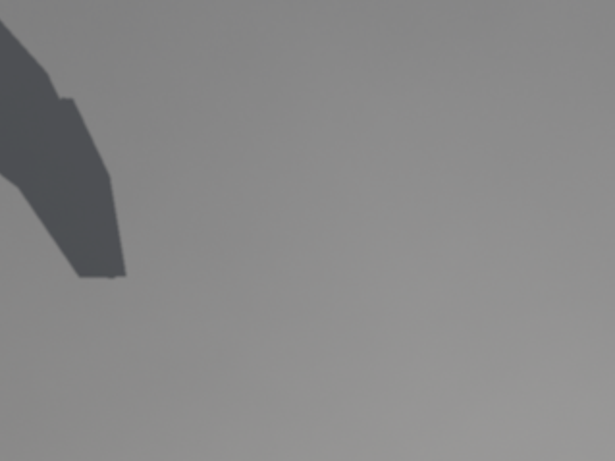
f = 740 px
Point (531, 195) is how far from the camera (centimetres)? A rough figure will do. I'd say 14 cm.
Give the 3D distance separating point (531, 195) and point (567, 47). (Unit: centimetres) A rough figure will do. 3 cm or so.
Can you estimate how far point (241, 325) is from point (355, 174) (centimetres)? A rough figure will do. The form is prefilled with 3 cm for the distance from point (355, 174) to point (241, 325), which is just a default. Somewhere around 4 cm.
